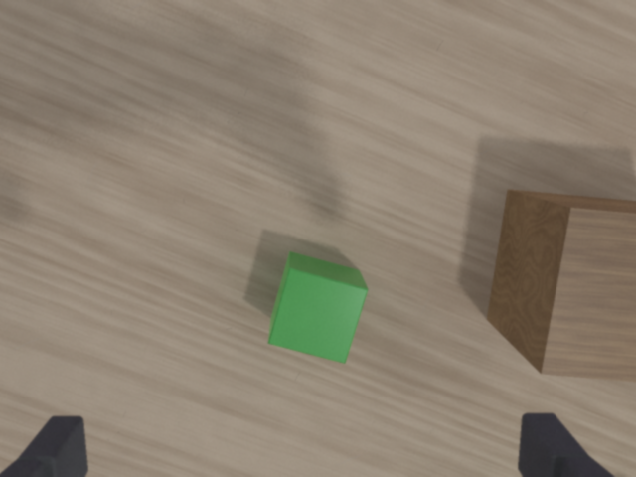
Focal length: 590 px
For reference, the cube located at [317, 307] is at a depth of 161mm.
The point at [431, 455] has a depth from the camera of 196mm.
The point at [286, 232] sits 179mm from the camera.
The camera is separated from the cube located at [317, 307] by 161mm.
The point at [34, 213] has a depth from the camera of 175mm.
